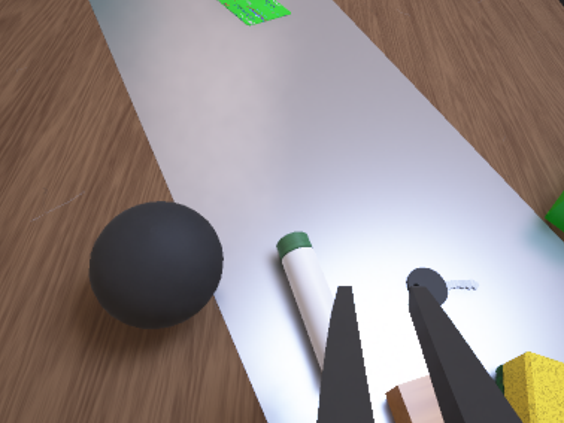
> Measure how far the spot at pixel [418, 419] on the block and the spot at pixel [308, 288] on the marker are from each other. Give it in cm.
7.6 cm.
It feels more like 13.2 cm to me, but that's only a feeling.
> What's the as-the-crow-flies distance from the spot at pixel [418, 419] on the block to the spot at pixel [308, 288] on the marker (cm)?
7.6 cm.
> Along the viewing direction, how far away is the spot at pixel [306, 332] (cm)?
21.5 cm.
